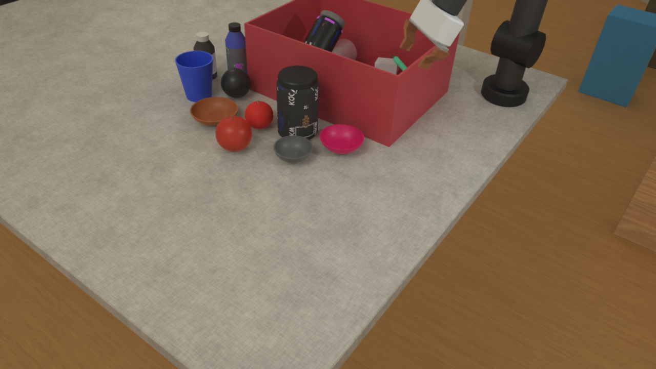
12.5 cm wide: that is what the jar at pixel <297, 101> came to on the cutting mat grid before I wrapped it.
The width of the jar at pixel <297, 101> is 12.5 cm.
